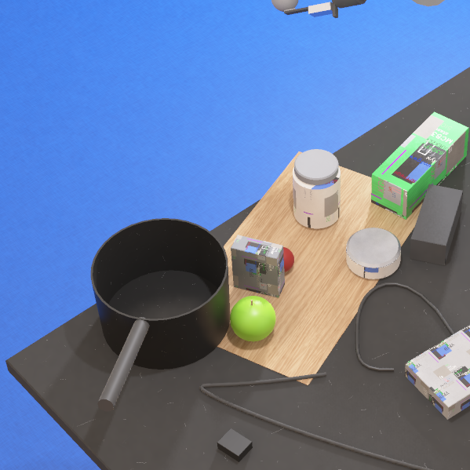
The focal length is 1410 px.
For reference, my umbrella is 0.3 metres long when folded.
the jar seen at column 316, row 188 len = 0.13 metres.
